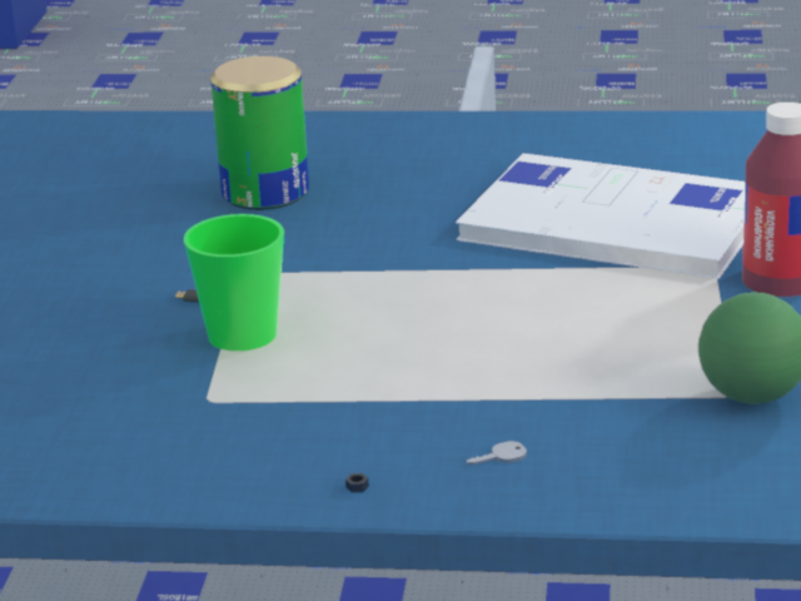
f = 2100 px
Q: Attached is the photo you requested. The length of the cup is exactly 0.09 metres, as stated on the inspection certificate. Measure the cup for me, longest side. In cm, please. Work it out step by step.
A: Physical span = 9.0 cm (from the question)
So the length is 9.0 cm.
